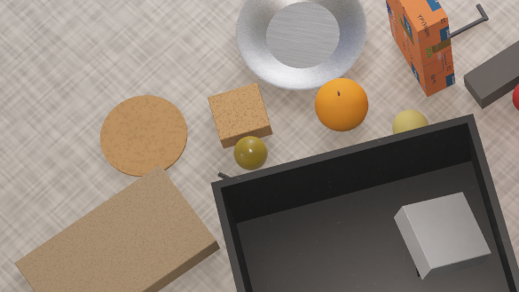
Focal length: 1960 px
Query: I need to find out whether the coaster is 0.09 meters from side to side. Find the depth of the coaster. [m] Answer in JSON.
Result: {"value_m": 2.31}
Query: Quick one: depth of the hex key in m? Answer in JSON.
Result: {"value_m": 2.36}
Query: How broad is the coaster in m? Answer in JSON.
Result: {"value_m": 0.1}
